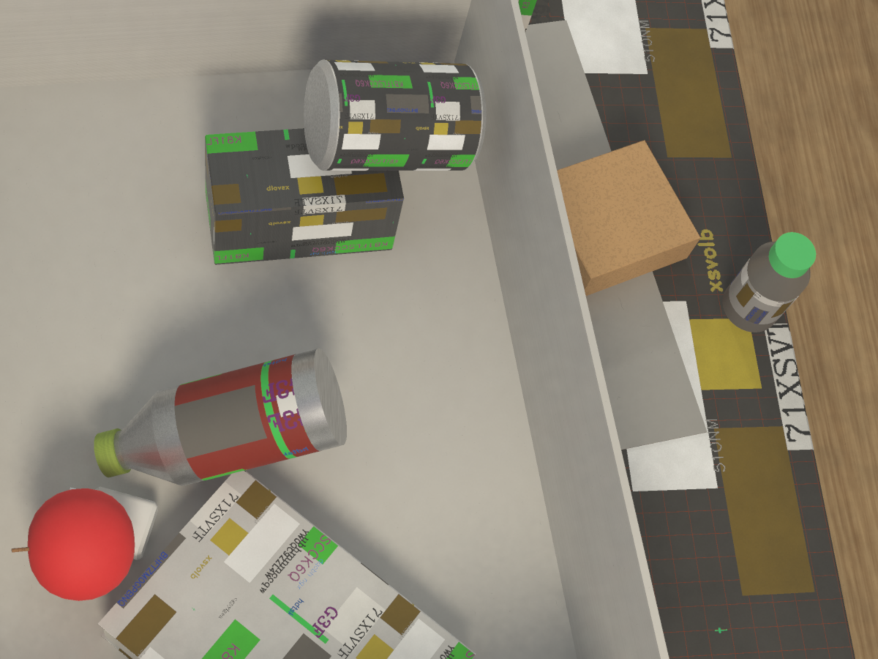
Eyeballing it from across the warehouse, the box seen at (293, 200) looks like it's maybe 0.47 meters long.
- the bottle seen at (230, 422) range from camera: 0.895 meters
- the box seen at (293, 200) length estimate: 0.135 meters
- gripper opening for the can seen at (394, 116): 0.072 meters
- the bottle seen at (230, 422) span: 0.163 meters
